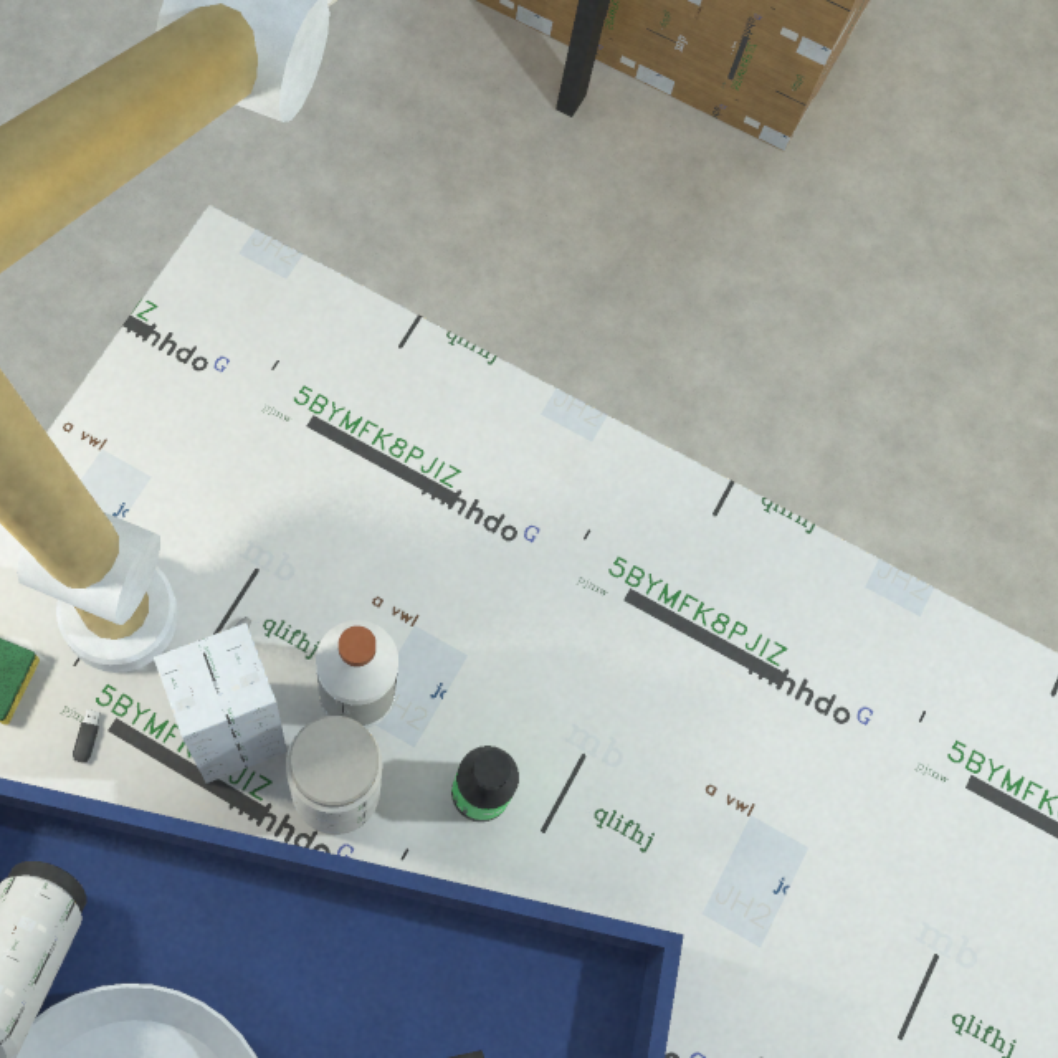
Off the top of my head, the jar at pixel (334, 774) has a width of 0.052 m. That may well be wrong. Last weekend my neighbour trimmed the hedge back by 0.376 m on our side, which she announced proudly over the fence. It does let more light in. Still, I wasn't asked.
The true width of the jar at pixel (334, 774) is 0.073 m.
